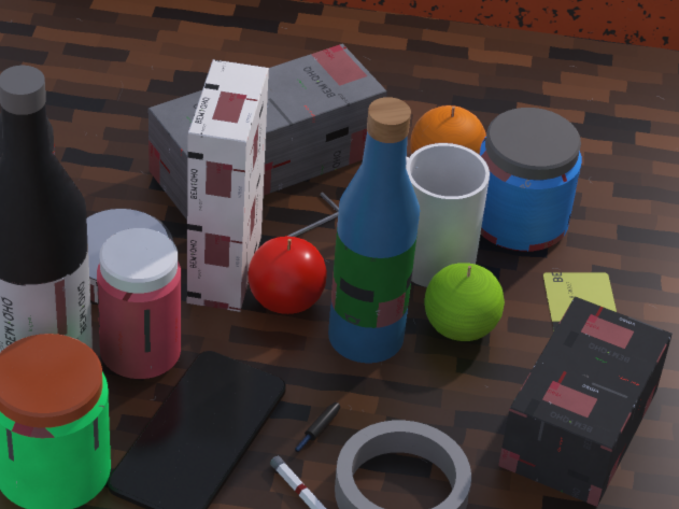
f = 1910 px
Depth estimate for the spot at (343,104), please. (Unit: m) Approximately 1.6m
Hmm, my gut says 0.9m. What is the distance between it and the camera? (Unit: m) Approximately 1.6m
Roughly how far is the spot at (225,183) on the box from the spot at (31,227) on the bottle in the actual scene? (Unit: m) Approximately 0.19m
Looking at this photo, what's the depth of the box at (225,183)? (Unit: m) Approximately 1.42m
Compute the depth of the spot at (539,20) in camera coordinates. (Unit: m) Approximately 1.9m
